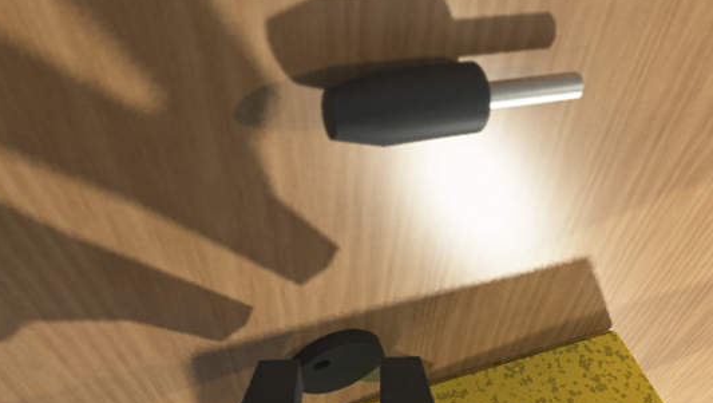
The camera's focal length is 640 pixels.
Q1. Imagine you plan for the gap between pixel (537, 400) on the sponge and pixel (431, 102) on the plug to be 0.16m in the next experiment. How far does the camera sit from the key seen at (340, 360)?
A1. About 0.14m.

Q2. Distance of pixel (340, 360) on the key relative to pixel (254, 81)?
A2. My estimate is 0.078m.

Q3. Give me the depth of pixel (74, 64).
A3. The camera is 0.071m from pixel (74, 64).

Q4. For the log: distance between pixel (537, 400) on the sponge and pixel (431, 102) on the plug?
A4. Roughly 0.123m in a straight line.

